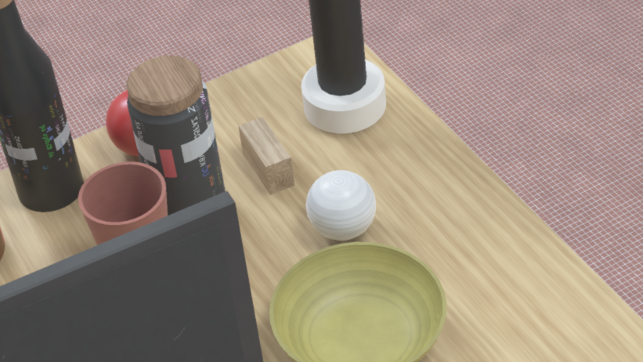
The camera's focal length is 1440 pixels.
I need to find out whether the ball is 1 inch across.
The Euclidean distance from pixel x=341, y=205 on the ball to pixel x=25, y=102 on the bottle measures 10.7 inches.
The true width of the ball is 2.2 inches.
